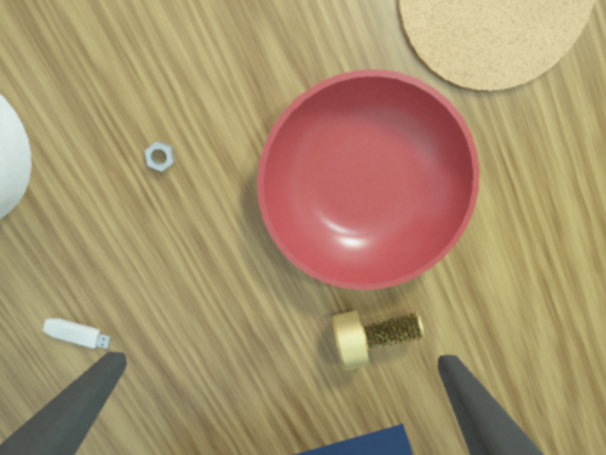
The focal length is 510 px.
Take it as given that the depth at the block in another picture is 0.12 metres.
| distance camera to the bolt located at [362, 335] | 0.26 metres. |
